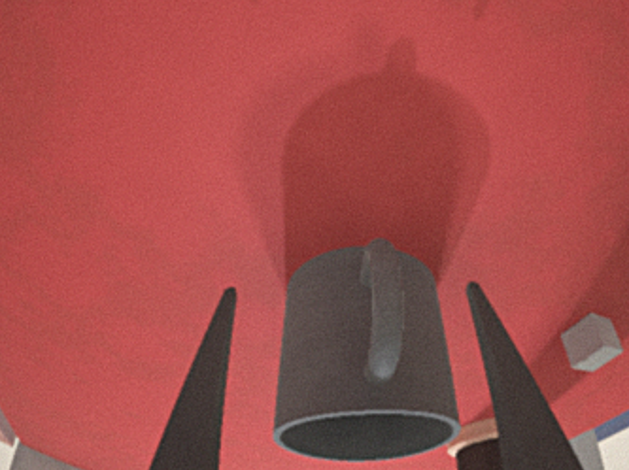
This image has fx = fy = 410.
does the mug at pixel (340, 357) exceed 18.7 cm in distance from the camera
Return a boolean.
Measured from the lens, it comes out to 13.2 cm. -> false
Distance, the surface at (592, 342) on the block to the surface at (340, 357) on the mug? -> It comes to 16.3 cm.
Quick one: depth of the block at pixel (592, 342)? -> It's 19.4 cm away.
